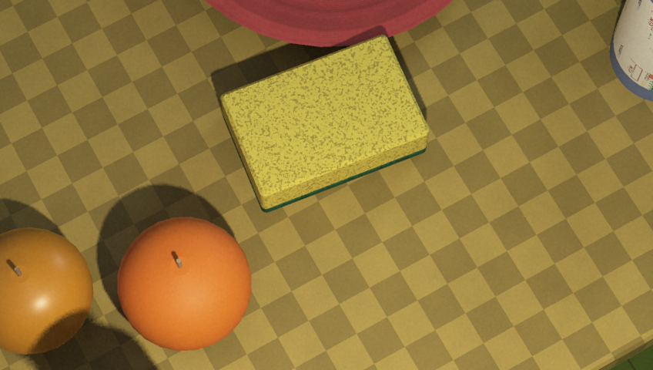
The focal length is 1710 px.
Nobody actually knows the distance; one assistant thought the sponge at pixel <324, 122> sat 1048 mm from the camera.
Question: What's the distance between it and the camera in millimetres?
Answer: 992 mm

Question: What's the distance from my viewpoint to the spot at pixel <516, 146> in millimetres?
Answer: 1022 mm

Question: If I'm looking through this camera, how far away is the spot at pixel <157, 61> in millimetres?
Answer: 1040 mm

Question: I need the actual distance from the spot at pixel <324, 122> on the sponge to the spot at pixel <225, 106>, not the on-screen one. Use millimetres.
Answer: 59 mm

